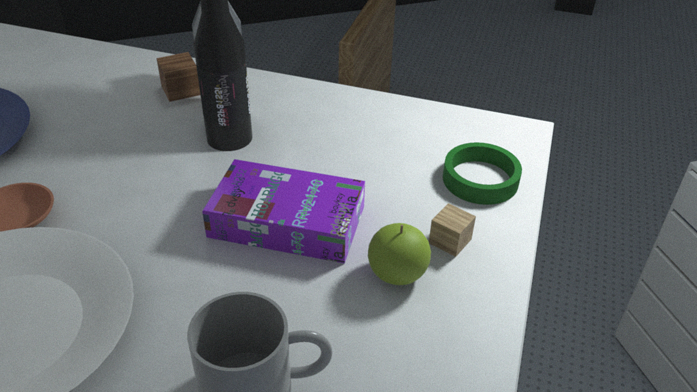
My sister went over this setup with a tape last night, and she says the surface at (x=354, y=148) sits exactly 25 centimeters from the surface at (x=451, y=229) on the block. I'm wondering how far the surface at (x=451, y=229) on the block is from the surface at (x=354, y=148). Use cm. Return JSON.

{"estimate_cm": 25}

